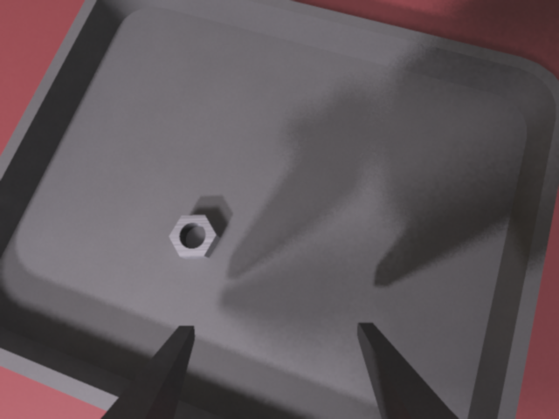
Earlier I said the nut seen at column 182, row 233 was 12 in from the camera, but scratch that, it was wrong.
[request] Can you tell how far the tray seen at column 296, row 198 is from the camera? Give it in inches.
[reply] 6
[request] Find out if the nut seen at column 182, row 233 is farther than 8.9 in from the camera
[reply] no
